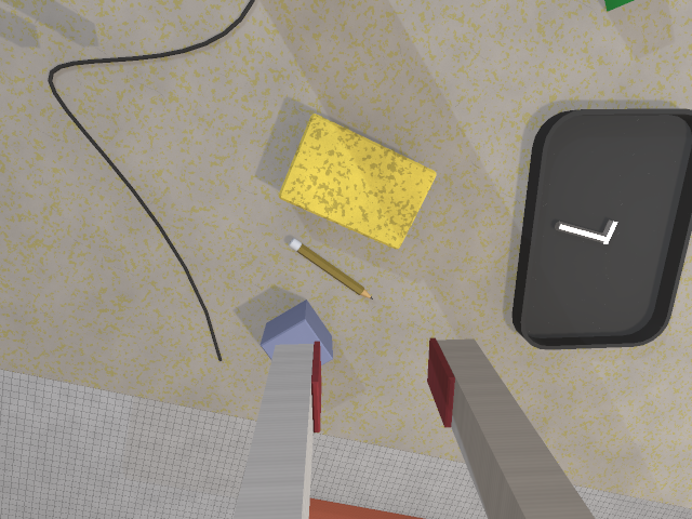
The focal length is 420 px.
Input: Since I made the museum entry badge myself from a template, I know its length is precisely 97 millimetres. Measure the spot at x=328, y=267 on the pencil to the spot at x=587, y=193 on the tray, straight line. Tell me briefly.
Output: Straight line: 244 millimetres.
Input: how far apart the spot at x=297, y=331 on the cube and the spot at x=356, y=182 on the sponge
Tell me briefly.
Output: Somewhere around 133 millimetres.
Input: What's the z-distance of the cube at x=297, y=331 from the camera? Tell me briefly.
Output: Roughly 351 millimetres from the viewpoint.
